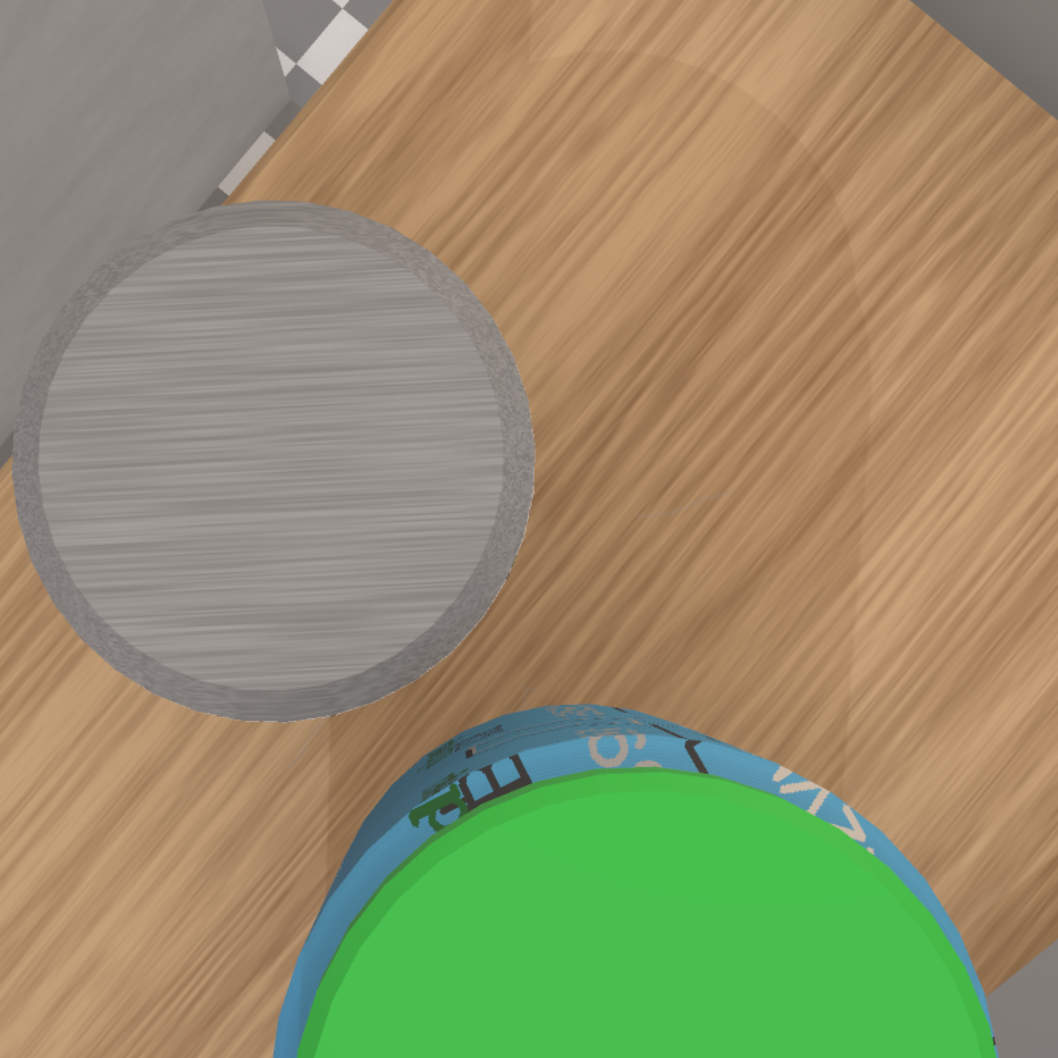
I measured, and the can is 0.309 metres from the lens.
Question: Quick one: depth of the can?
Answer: 0.309 metres

